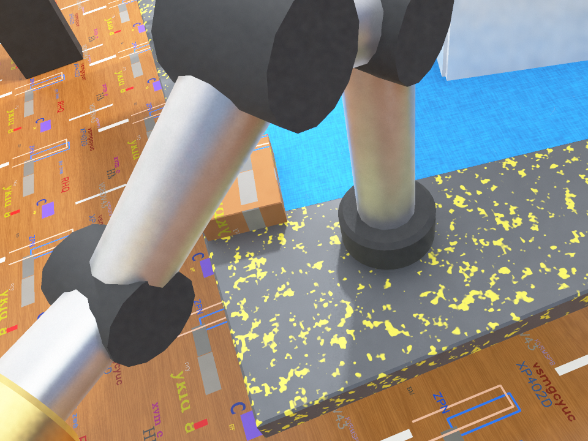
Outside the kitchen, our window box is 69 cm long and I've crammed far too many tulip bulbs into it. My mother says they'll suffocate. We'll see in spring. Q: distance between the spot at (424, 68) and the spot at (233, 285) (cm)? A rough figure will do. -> 23 cm.
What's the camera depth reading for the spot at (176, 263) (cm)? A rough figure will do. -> 26 cm.
